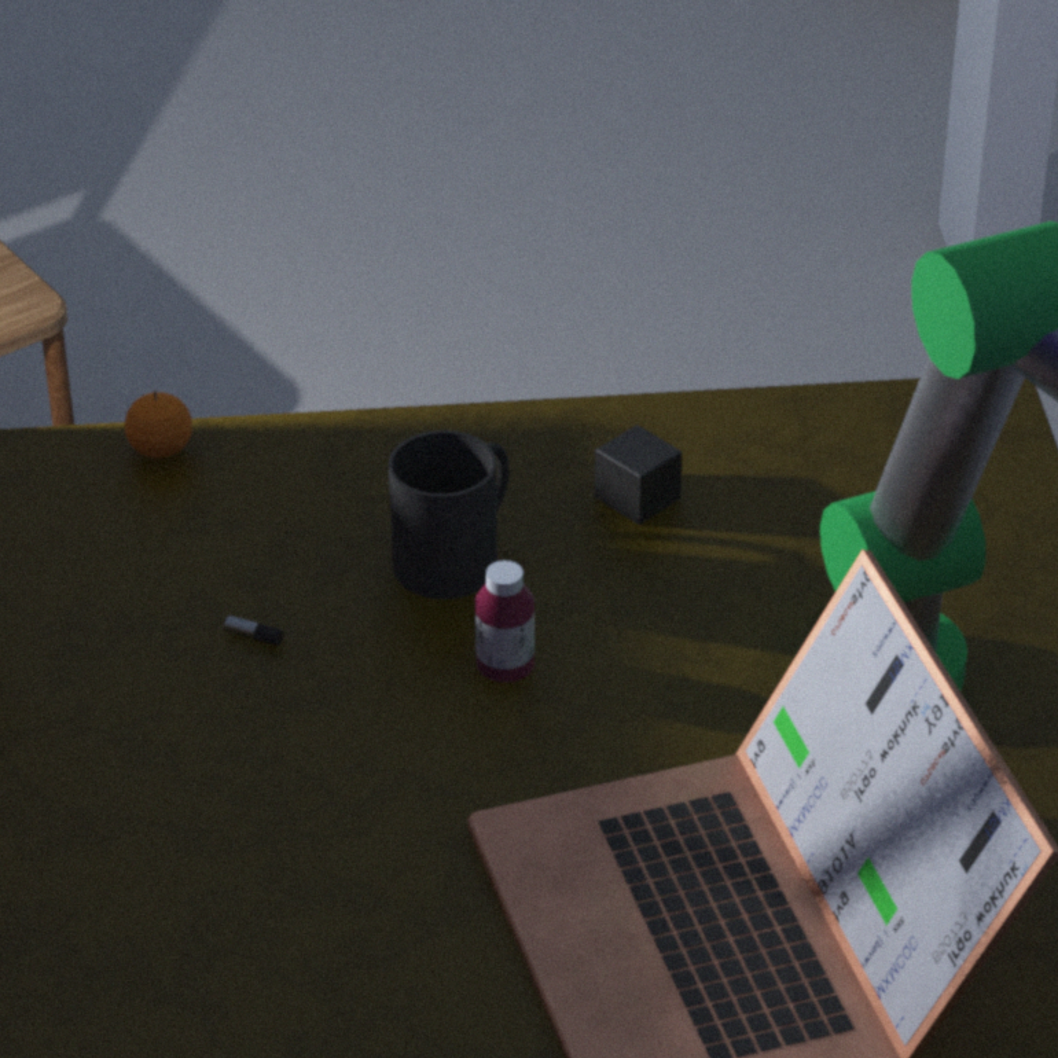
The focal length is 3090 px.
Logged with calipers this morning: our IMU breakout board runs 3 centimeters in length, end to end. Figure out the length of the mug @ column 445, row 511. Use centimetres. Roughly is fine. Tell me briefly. About 14 centimeters.
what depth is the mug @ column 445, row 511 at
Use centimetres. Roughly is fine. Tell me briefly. Maybe 261 centimeters.
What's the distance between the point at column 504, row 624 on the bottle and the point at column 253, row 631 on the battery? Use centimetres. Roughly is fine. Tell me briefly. About 23 centimeters, straight-line.
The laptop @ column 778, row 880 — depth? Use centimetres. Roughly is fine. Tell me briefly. Somewhere near 239 centimeters.
